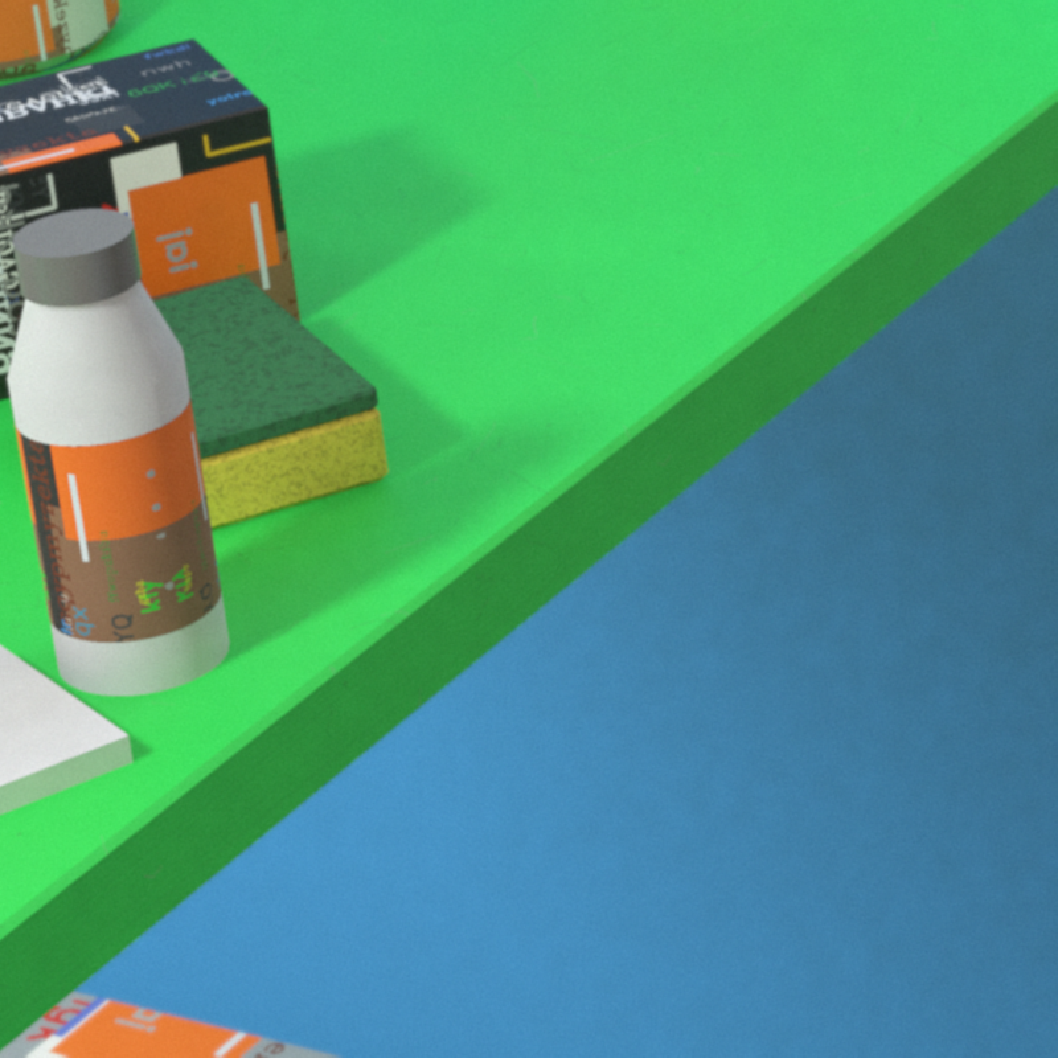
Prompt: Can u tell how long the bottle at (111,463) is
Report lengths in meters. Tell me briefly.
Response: Somewhere around 0.12 meters.

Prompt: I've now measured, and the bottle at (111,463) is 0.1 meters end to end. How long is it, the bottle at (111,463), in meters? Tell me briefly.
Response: 0.1 meters end to end.

